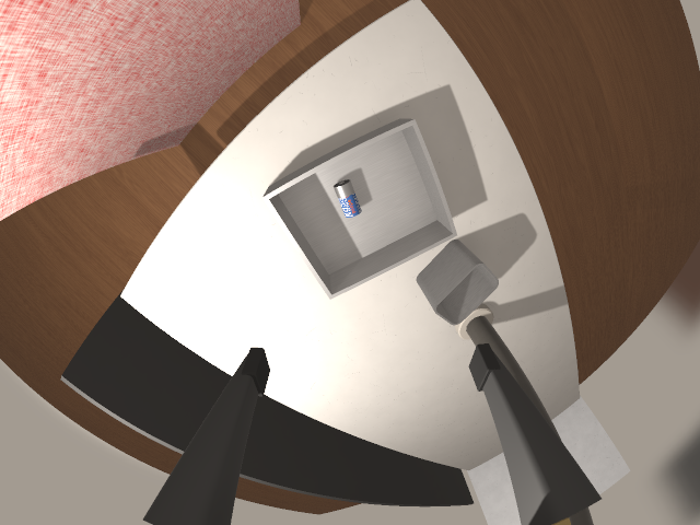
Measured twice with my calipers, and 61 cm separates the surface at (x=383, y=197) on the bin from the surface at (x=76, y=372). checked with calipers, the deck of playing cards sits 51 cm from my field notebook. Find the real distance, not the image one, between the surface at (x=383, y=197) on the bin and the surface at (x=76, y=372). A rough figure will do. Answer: 61 cm
